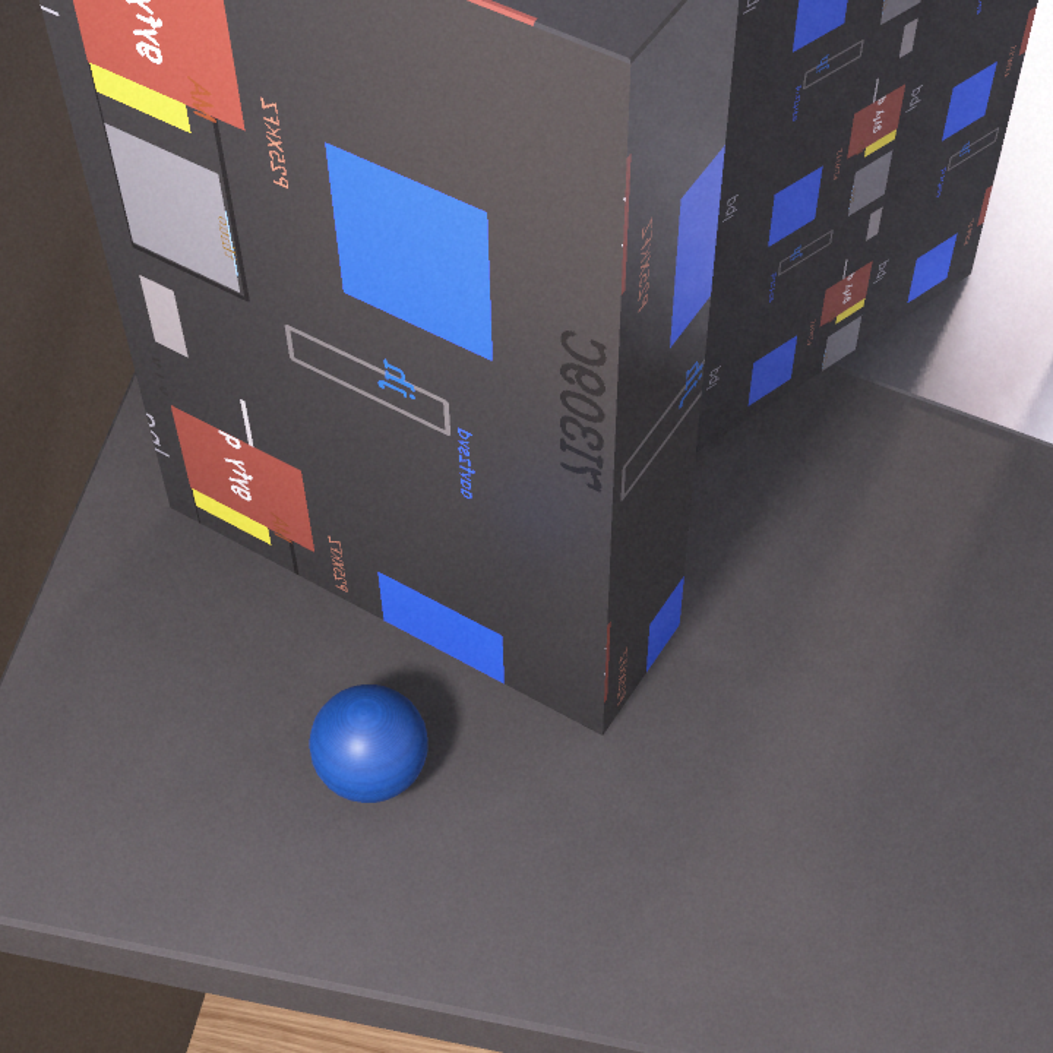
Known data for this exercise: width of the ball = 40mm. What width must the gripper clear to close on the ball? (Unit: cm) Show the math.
Physical size = 4.0 cm (your figure)
Answer: 4.0 cm
